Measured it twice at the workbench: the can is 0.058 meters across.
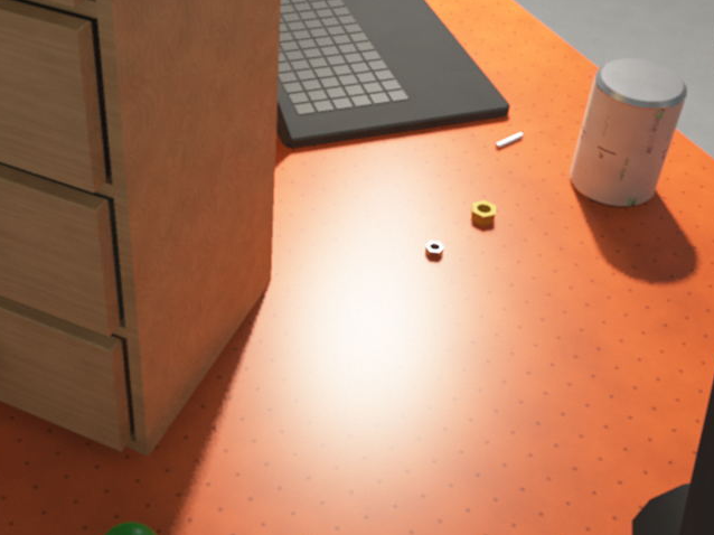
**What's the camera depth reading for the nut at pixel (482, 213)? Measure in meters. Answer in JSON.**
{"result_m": 0.734}

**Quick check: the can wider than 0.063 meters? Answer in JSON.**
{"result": false}

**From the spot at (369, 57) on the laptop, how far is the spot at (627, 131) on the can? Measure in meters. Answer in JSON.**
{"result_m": 0.245}

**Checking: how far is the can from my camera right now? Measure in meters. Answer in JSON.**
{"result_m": 0.711}

